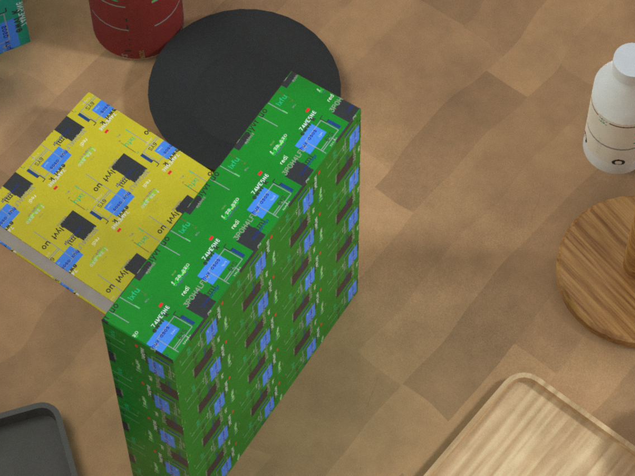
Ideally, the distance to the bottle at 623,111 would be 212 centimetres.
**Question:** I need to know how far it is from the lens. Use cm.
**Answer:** 176 cm

